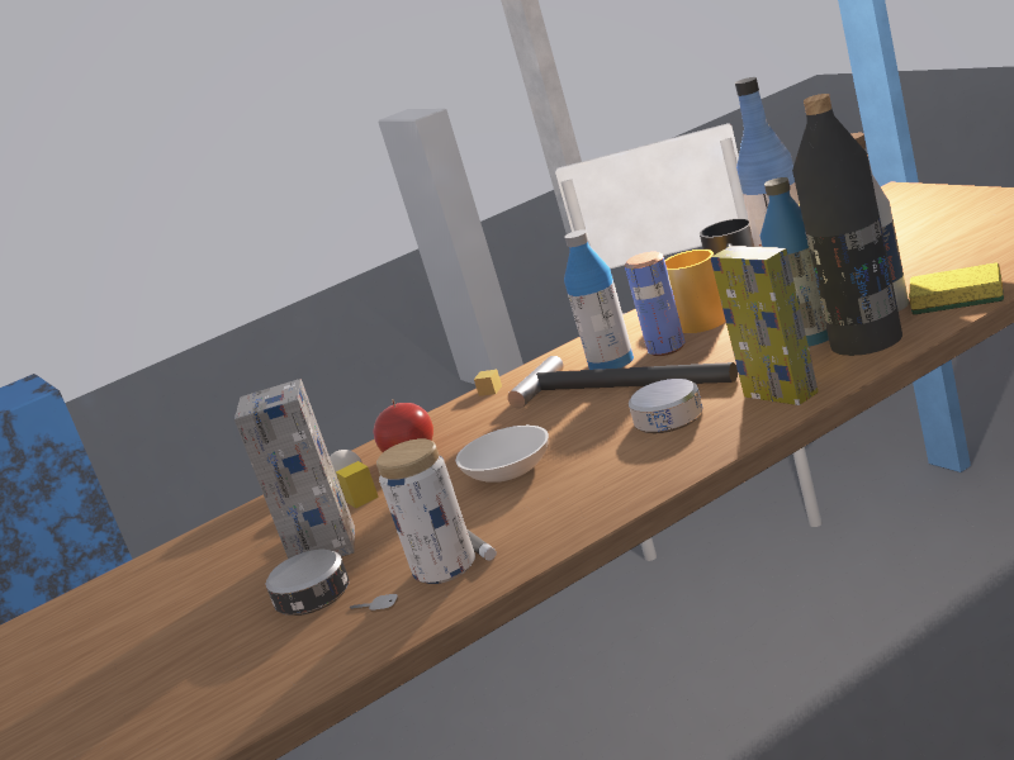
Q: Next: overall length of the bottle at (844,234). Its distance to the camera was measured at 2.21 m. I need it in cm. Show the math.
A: Distance from the camera = 221.0 cm (given)
Opposite edges: (816, 96), (867, 353)
Size in pixels = sqrt((867 - 816)^2 + (353 - 96)^2) = 262 px
Focal length ≈ 1370 px
Actual size = distance from the camera * size in pixels / focal length = 221.0 * 262 / 1370 = 42.3 cm
